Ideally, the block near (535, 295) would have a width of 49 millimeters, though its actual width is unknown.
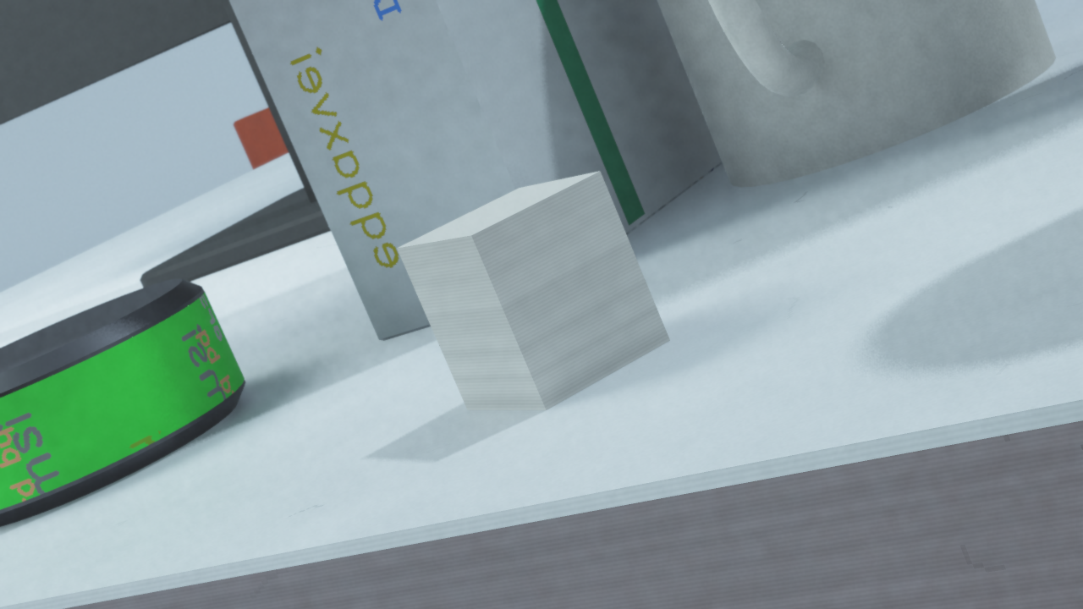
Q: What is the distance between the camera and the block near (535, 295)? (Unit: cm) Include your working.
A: Actual size ≈ 4.3 cm
Edges: (437, 340), (634, 254)
Size in pixels = sqrt((634 - 437)^2 + (340 - 254)^2) = 215 px
Focal length ≈ 1940 px
Distance from the camera = focal length * actual size / size in pixels = 1940 * 4.3 / 215 = 38.8 cm
